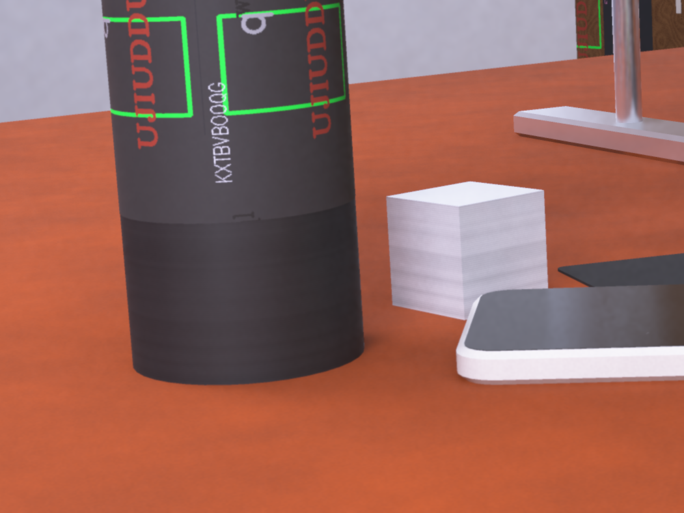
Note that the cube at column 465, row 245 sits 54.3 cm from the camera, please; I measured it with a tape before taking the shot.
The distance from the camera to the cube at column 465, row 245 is 54.3 cm.
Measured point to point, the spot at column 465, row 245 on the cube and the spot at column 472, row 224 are 0.7 cm apart.
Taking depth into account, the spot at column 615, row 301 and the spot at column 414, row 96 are 68.7 cm apart.
